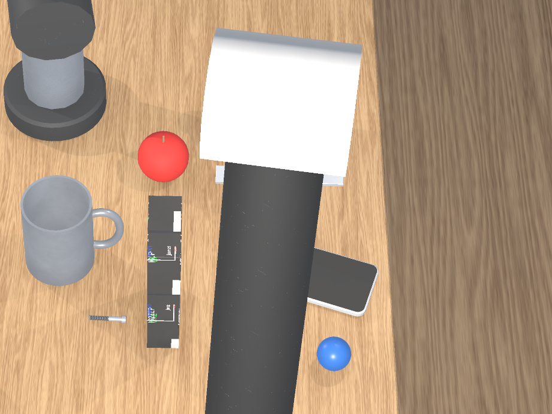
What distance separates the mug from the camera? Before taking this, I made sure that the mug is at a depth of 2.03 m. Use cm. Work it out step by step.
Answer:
Distance from the camera ≈ 203.0 cm (your figure)
So the depth is 203.0 cm.
